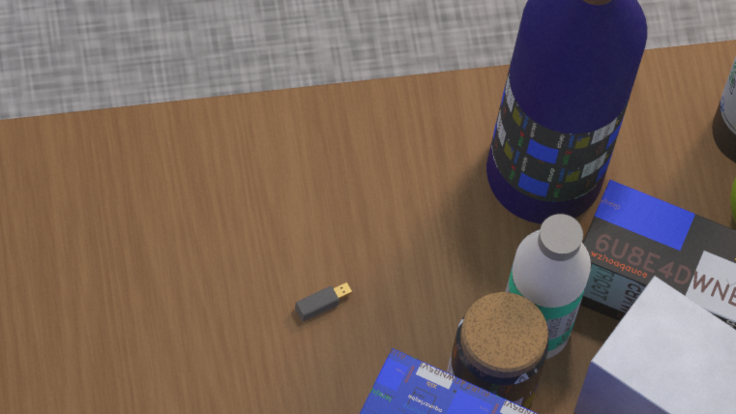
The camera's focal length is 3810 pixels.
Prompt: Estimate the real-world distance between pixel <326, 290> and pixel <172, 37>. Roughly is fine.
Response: 3 feet

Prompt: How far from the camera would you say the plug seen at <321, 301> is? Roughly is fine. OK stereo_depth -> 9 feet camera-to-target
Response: 9 feet

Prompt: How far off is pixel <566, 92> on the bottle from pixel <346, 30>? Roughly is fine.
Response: 3 feet

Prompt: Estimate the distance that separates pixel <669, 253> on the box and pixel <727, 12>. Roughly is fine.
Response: 3 feet

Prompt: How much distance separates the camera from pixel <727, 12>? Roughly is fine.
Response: 12 feet

